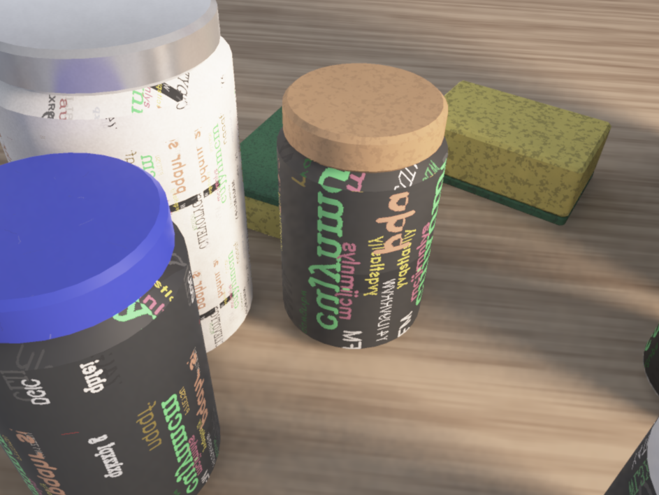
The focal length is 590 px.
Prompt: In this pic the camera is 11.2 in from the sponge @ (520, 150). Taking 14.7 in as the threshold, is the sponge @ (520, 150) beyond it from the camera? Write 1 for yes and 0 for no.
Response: 0

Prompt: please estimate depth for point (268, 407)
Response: 8.4 in.

